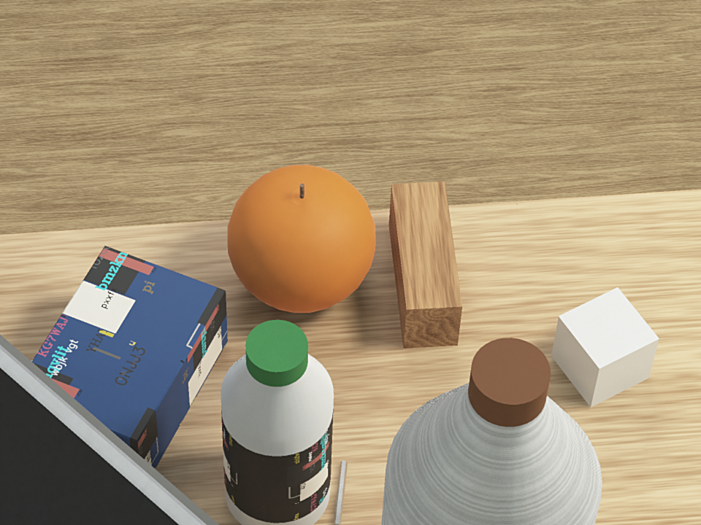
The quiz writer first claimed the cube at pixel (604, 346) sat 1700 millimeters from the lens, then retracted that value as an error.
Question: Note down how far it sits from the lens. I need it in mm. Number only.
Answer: 1118

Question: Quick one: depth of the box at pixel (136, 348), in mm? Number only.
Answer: 1095

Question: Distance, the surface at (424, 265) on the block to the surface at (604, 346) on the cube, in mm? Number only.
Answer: 109

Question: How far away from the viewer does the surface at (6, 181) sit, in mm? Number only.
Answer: 2285

